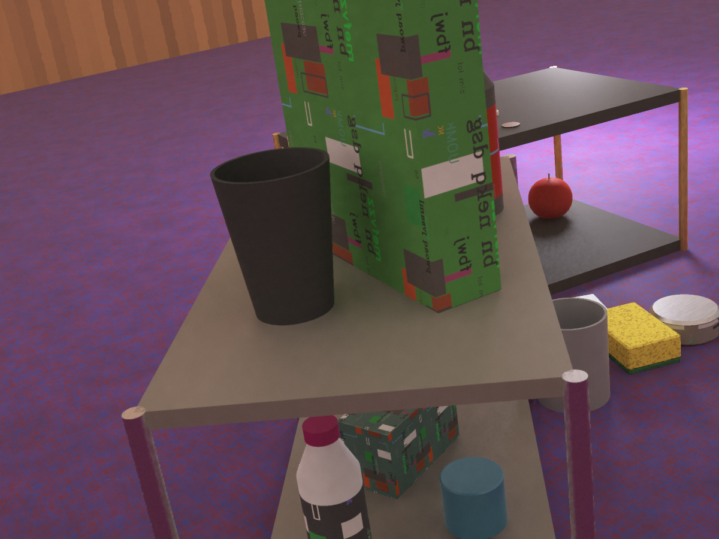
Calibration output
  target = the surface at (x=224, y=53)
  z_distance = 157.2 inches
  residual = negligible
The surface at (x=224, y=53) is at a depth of 157.2 inches.
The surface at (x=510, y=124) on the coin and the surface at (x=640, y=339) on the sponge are 13.6 inches apart.
